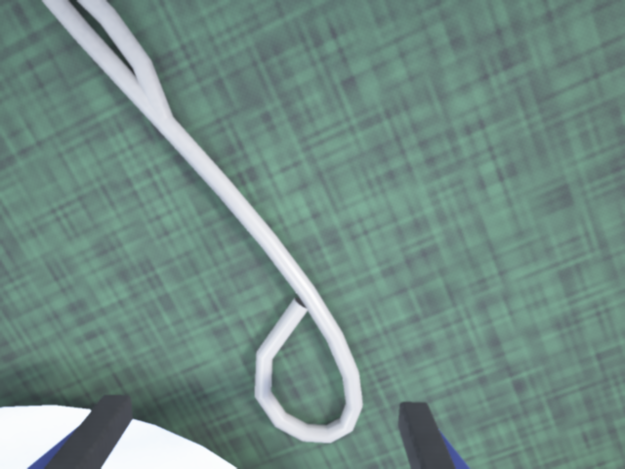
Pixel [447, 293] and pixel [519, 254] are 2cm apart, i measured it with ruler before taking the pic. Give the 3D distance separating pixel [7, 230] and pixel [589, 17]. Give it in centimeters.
14.8
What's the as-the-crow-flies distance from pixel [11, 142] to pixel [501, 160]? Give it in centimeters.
11.9
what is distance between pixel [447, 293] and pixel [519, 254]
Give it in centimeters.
2
